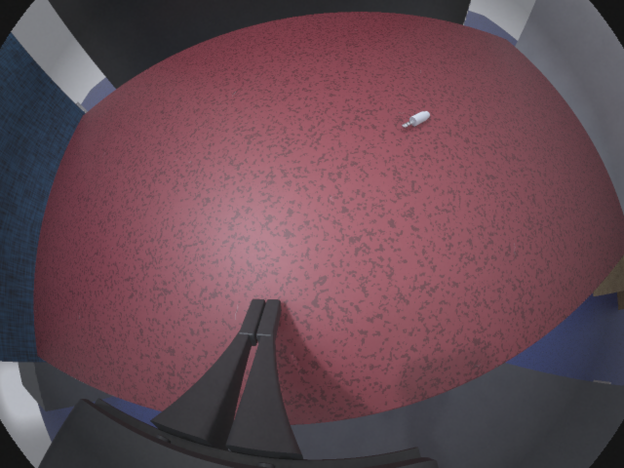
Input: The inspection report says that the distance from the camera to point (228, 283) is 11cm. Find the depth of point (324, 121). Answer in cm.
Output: 13.6cm
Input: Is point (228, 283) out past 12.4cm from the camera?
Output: nope
